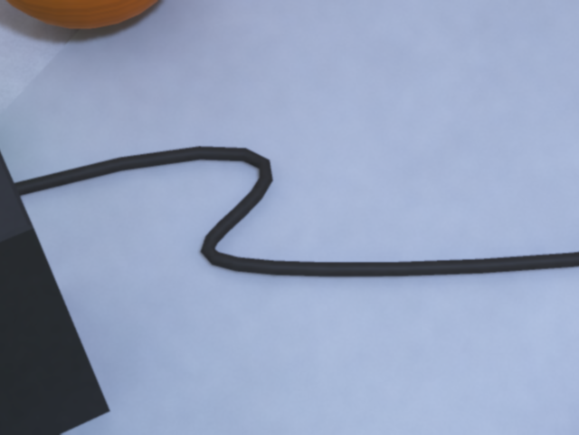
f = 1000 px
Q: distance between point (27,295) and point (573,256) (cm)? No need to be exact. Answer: 16
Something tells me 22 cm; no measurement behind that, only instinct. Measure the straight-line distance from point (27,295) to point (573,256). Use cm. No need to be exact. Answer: 16
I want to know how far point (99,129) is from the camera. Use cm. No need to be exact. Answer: 32
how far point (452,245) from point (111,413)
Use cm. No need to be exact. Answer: 11
